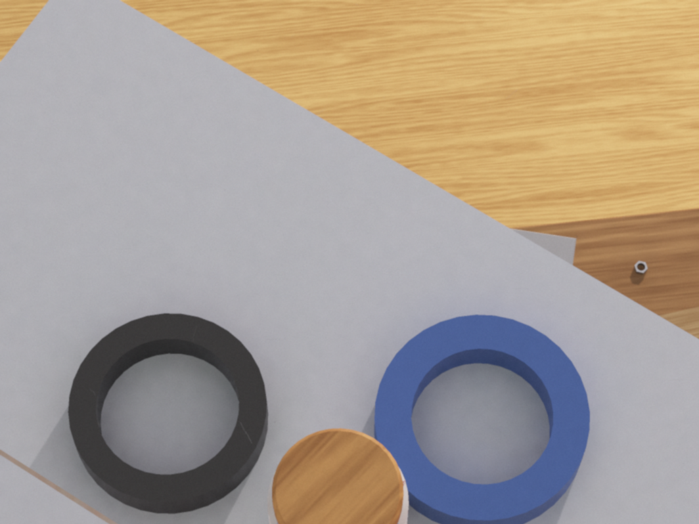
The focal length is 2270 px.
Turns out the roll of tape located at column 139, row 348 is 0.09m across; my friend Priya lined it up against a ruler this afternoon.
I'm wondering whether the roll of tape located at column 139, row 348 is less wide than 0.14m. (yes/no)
yes
